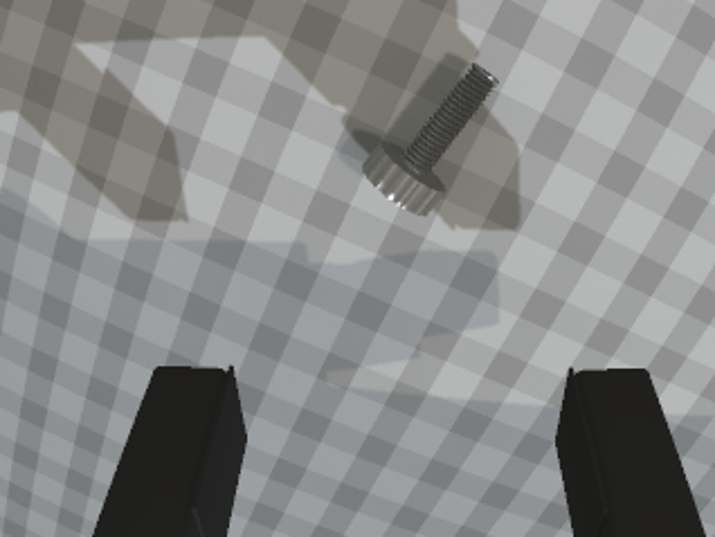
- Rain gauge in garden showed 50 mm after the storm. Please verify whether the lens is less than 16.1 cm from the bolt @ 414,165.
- yes
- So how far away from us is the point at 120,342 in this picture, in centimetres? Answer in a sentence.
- Relative to the camera, the point at 120,342 sits at a depth of 15.5 cm.
